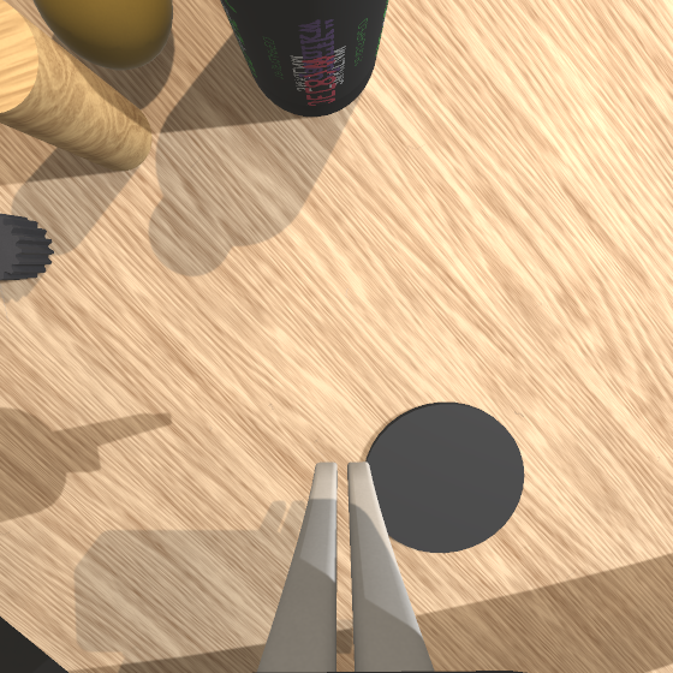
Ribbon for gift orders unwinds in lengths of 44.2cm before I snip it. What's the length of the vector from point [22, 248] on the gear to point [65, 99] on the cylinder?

~8.4cm

